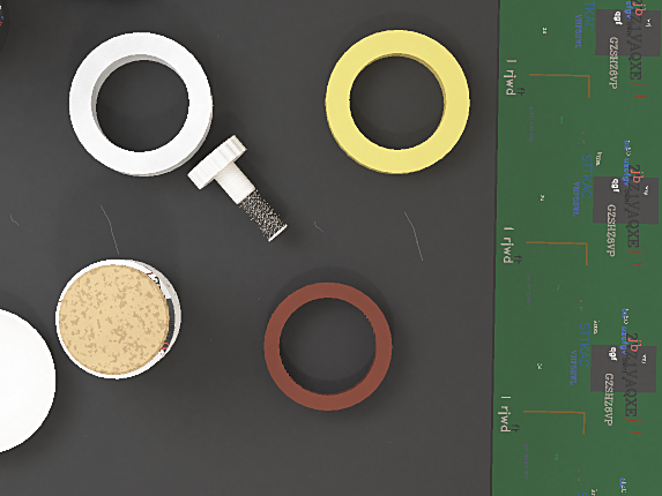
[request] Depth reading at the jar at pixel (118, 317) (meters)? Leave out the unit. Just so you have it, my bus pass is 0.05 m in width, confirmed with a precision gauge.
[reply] 1.6
